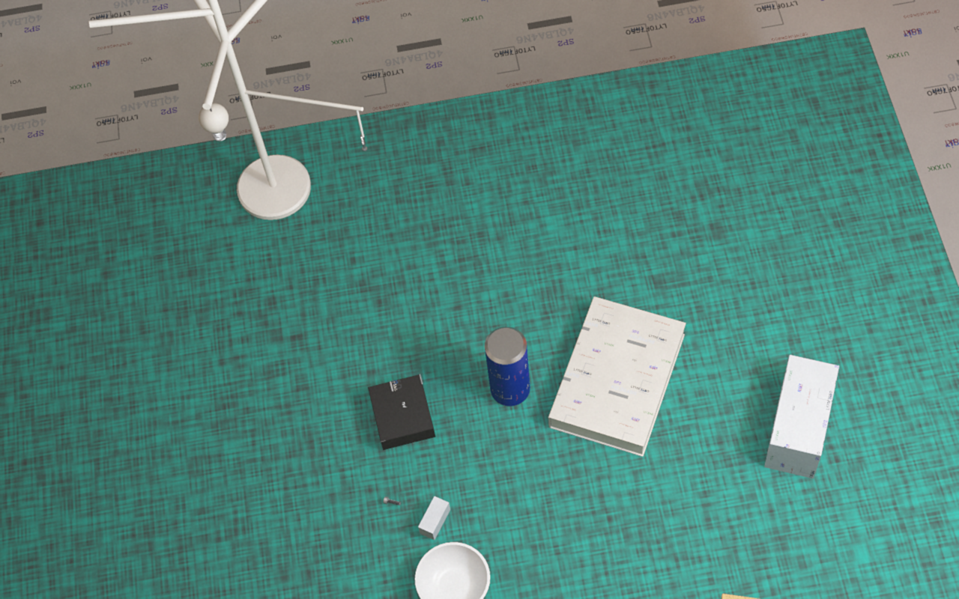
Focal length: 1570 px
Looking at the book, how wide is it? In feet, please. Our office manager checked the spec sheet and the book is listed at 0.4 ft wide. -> 0.4 ft.
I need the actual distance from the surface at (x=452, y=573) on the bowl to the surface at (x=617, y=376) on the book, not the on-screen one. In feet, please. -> 1 ft.
